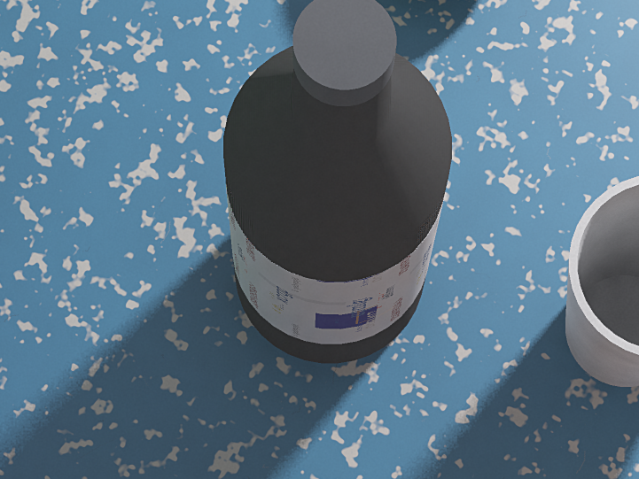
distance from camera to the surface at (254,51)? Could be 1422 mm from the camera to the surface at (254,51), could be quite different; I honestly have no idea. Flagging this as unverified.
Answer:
about 1067 mm
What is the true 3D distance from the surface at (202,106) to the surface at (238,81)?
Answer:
about 18 mm
